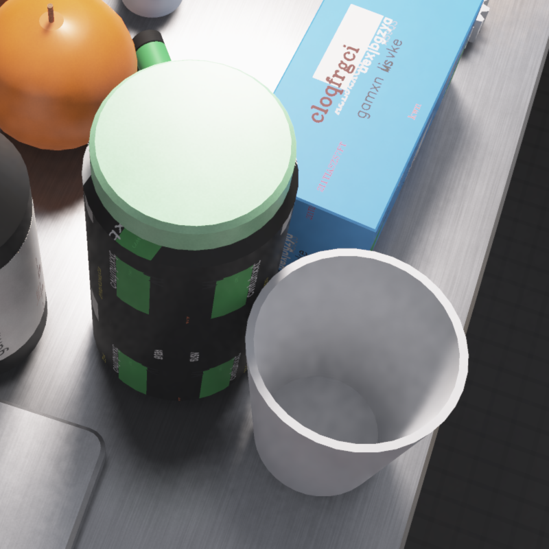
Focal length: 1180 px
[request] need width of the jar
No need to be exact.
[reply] 7 centimetres
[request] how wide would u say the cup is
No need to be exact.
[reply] 9 centimetres
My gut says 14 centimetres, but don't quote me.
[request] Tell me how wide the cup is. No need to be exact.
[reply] 9 centimetres
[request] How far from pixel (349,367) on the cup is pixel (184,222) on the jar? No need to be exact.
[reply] 15 centimetres
